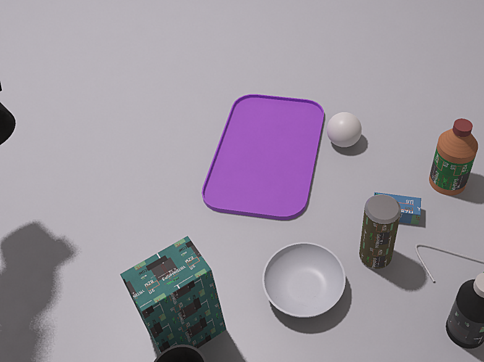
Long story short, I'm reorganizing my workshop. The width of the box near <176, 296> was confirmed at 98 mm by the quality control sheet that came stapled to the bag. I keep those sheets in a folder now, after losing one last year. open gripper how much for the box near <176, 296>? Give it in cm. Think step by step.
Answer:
Real size: about 9.8 cm (from the question)
There's nothing to calculate: the width is 9.8 cm.
